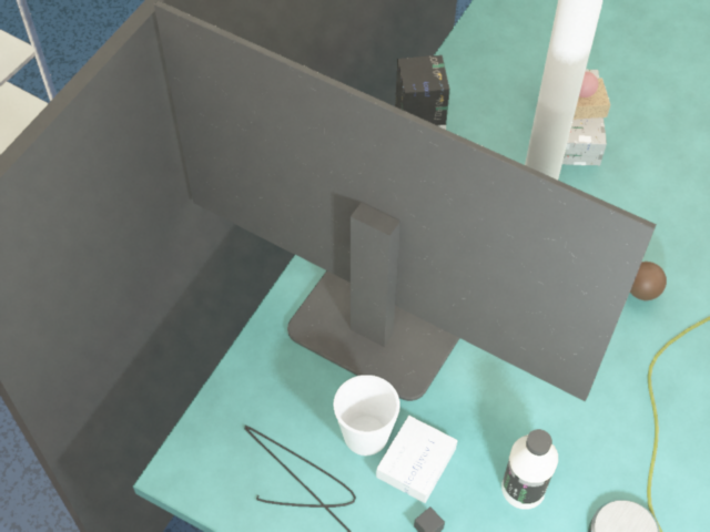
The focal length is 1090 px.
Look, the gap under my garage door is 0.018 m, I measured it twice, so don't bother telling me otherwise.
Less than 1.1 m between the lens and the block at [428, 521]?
no
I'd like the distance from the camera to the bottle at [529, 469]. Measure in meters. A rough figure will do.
1.3
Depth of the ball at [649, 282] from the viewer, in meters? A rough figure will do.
1.5
